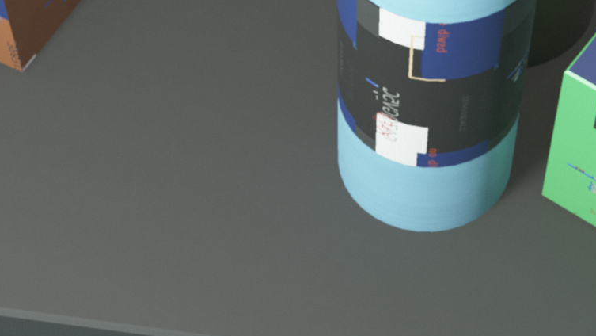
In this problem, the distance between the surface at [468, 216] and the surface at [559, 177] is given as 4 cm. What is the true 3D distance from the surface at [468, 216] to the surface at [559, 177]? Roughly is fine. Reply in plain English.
It comes to 4 cm.
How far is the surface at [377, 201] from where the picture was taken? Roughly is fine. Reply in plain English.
The depth is 69 cm.
